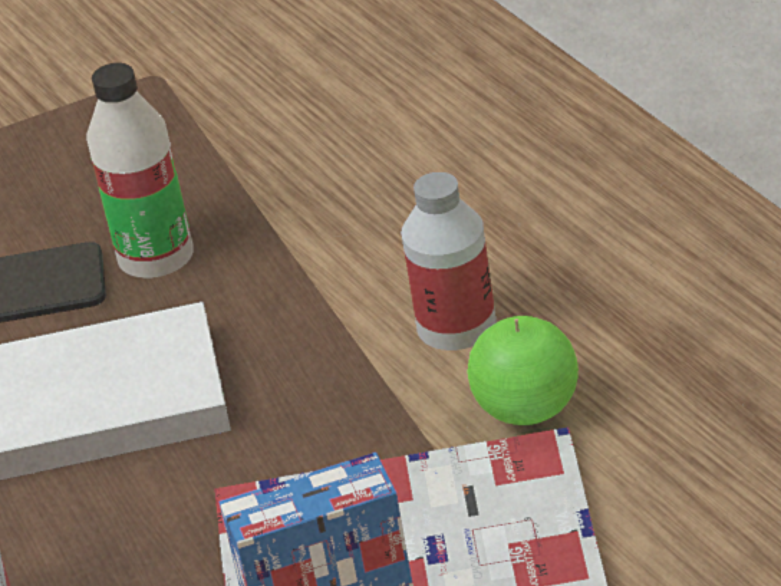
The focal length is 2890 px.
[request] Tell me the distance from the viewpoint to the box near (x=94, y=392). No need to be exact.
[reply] 2m
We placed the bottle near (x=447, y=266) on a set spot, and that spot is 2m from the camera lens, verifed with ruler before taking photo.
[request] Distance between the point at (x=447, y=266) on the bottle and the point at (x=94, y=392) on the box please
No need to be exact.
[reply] 0.3m
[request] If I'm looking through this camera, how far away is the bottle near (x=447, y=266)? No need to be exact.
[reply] 2m
